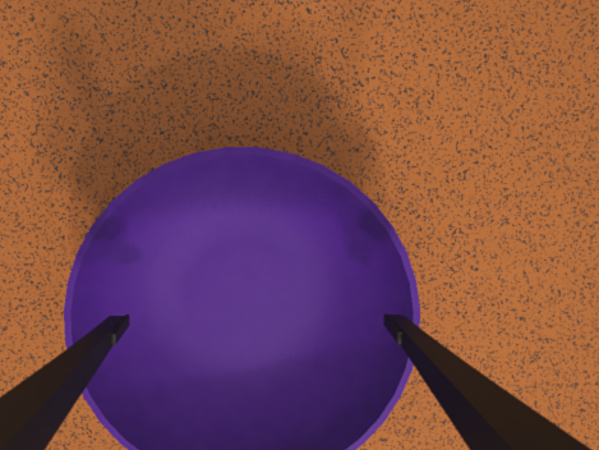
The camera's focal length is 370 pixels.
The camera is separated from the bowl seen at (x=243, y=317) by 0.2 m.
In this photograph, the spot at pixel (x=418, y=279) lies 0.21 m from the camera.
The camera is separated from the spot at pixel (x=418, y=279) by 0.21 m.
